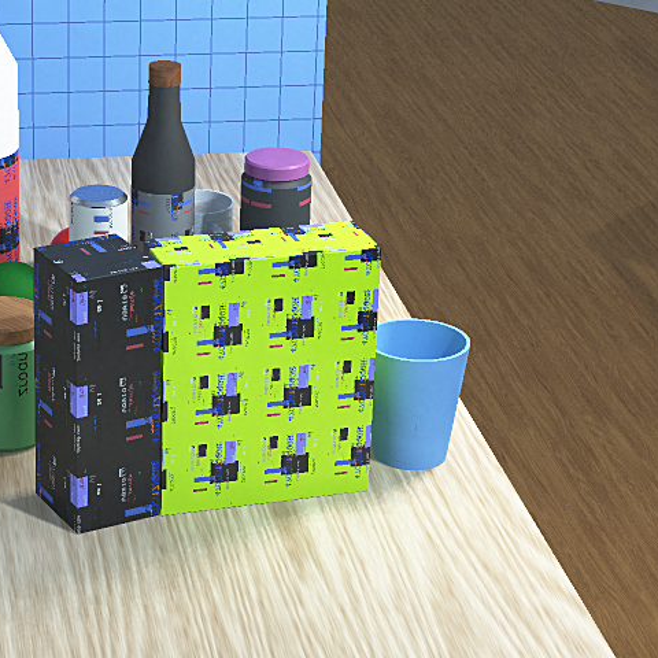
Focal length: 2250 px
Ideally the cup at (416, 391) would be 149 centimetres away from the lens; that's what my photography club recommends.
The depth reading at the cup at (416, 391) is 179 centimetres.
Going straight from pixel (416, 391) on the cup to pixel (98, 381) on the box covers 27 centimetres.
